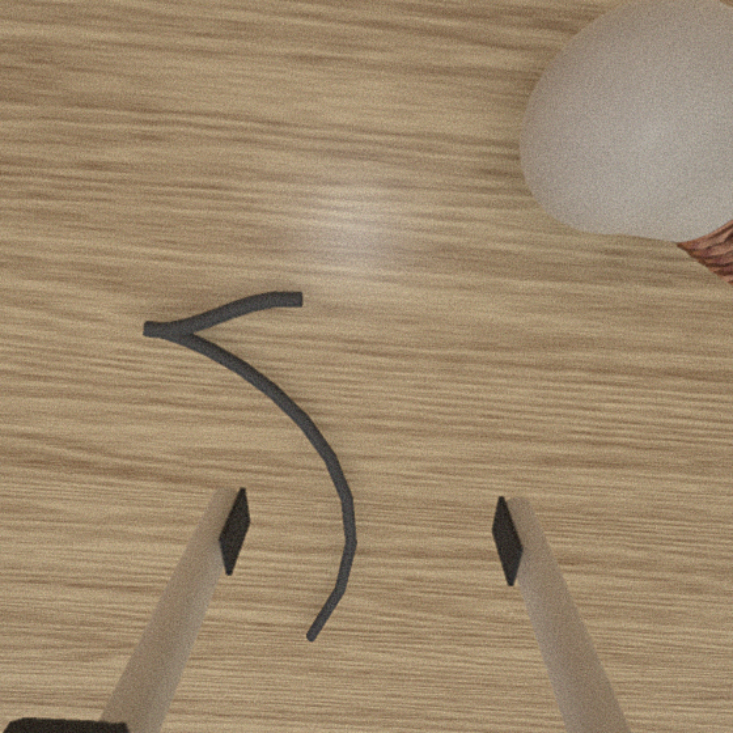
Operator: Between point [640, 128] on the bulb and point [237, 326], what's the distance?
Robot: Around 125 mm.
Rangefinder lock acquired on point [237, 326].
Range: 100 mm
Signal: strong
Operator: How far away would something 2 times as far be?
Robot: That would be 200 mm.
